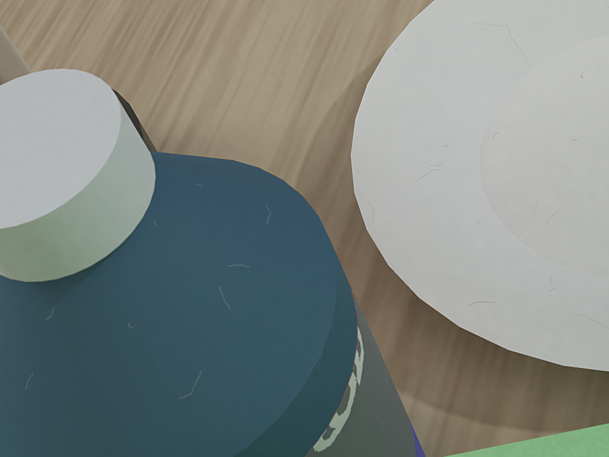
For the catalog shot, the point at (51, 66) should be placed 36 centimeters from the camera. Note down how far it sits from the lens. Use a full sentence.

The scene depth at the point at (51, 66) is 40.9 centimeters.

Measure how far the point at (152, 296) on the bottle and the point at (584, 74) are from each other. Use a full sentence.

Measured in 3D, the distance from the point at (152, 296) on the bottle to the point at (584, 74) is 20.5 centimeters.

